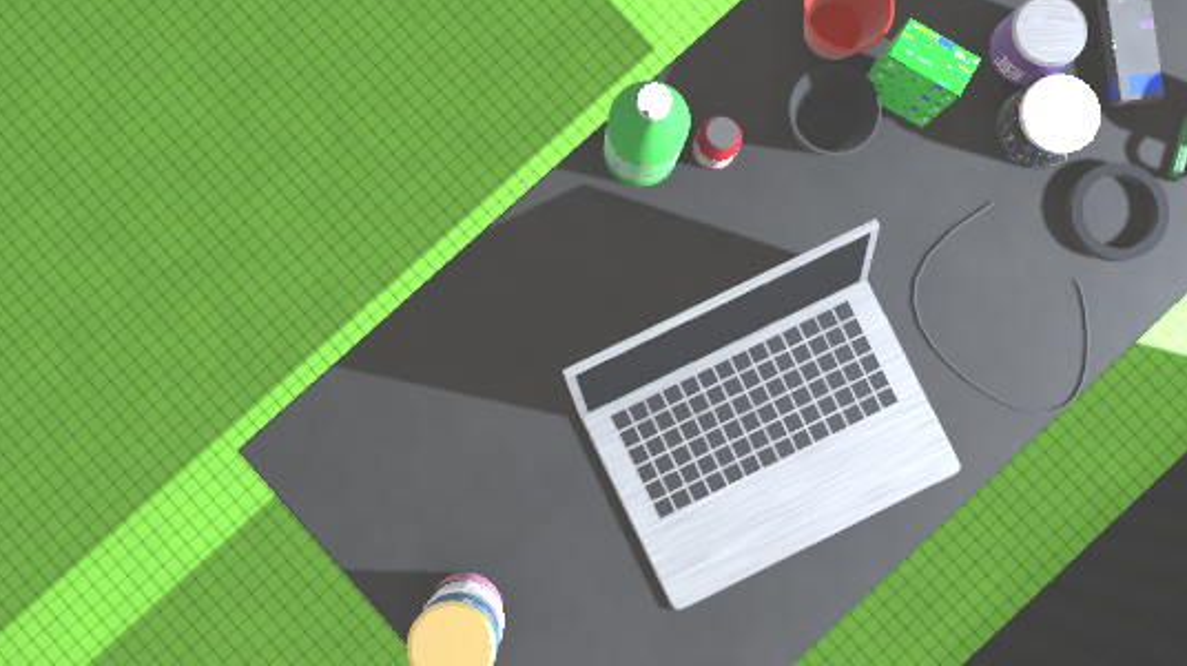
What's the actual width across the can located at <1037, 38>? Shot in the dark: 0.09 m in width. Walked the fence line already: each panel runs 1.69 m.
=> 0.07 m.
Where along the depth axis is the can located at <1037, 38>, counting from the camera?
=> 1.97 m.
